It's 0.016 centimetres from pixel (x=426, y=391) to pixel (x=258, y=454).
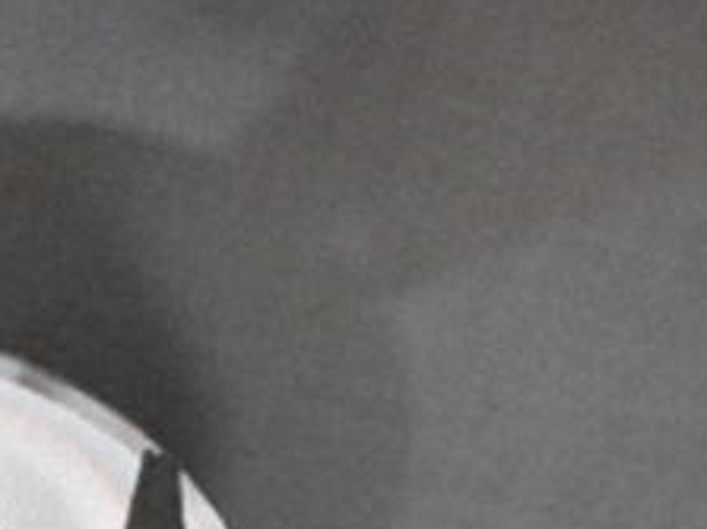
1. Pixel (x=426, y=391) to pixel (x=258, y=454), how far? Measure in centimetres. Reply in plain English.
I think there's been a mix-up: it looks like 2.9 centimetres, not 0.016 centimetres.
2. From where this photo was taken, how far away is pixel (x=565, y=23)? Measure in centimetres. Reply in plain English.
Looks like 14 centimetres.
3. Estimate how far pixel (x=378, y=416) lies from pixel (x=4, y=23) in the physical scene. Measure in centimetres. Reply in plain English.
It's about 8.1 centimetres.
